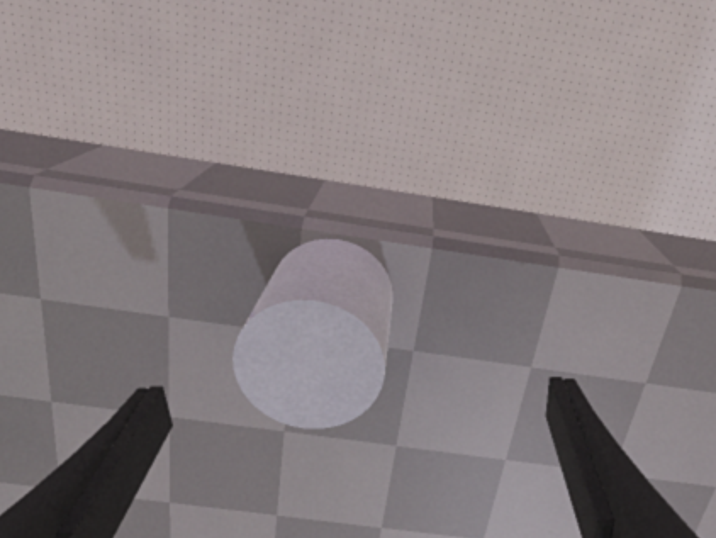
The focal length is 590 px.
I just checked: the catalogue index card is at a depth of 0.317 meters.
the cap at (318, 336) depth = 0.093 meters
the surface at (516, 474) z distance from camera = 0.134 meters
